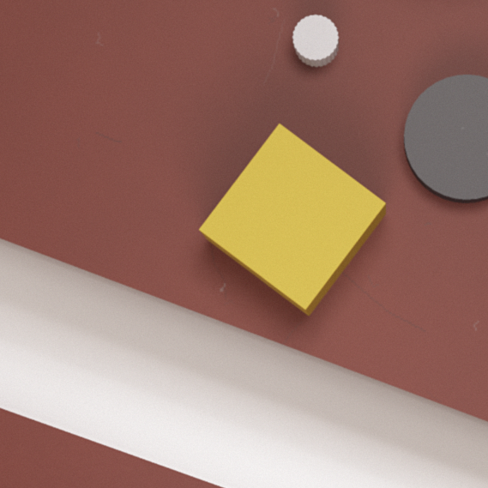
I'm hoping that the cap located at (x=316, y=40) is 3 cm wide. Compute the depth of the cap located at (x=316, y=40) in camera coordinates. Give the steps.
True size ≈ 2.0 cm
Opposite edges: (294, 44), (338, 37)
Apparent size = √((338 − 294)² + (44 − 37)²) = 45 px
Focal length ≈ 3100 px
Distance = focal length × true size ÷ apparent size = 3100 × 2.0 ÷ 45 = 137.8 cm
